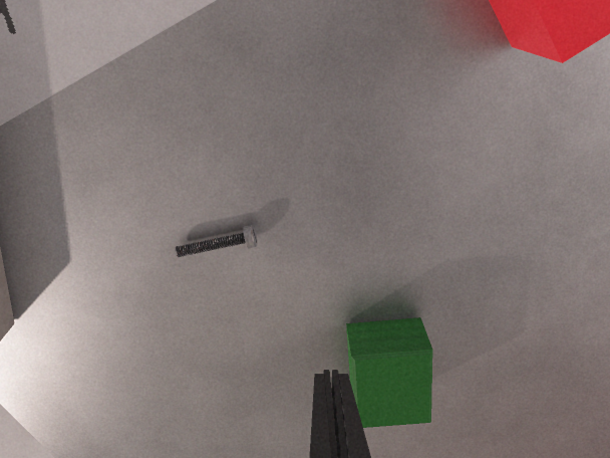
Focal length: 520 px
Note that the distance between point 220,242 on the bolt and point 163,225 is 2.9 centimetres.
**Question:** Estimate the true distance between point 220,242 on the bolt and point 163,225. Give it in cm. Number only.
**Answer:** 2.9

